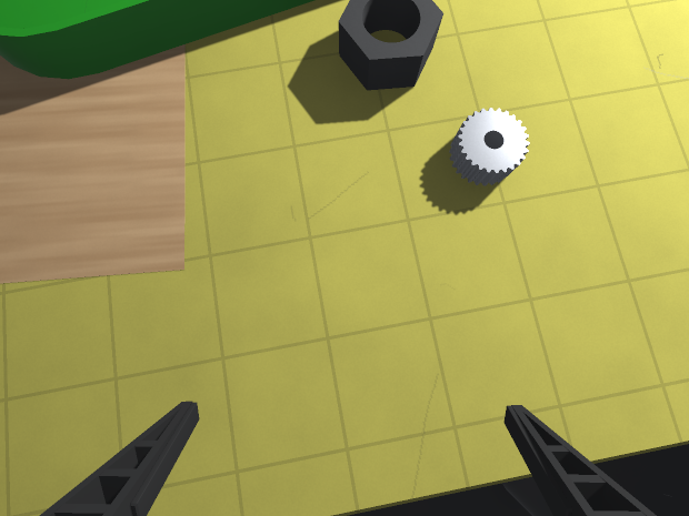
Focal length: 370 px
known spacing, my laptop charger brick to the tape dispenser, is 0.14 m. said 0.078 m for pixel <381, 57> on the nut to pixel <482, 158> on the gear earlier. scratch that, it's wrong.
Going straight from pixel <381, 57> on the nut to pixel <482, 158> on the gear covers 0.059 m.
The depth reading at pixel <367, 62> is 0.156 m.
